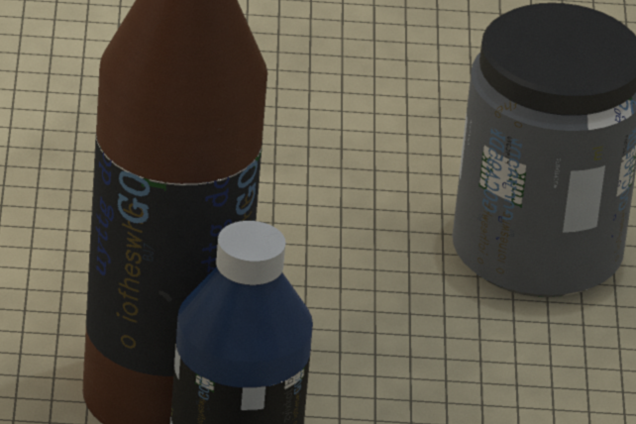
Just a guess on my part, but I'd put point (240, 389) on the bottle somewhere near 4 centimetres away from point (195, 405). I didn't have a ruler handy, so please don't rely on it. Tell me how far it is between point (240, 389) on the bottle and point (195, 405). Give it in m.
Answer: 0.03
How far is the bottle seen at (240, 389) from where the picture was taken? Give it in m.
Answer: 1.94
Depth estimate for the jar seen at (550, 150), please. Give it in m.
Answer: 2.1
